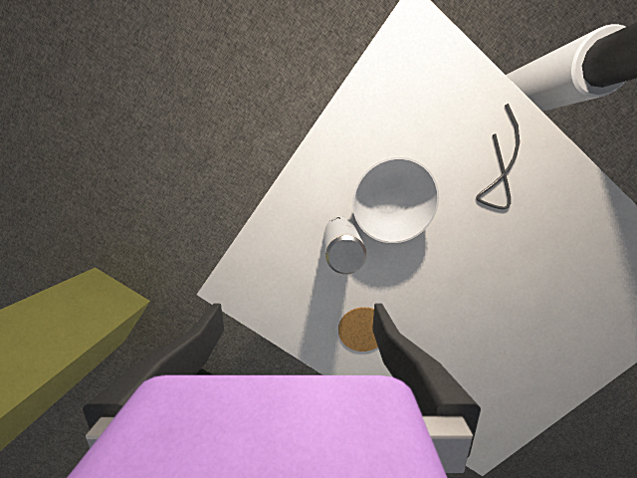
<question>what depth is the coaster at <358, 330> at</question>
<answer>Approximately 506 mm.</answer>
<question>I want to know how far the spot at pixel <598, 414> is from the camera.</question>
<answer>Approximately 1453 mm.</answer>
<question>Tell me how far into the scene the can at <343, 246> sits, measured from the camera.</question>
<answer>Approximately 323 mm.</answer>
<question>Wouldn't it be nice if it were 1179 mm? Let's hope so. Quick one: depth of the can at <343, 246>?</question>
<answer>Approximately 323 mm.</answer>
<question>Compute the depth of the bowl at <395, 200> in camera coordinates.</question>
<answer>Approximately 435 mm.</answer>
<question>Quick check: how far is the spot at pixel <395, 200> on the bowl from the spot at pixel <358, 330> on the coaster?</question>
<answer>Approximately 260 mm.</answer>
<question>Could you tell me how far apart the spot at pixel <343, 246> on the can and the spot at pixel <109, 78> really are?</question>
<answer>Approximately 1299 mm.</answer>
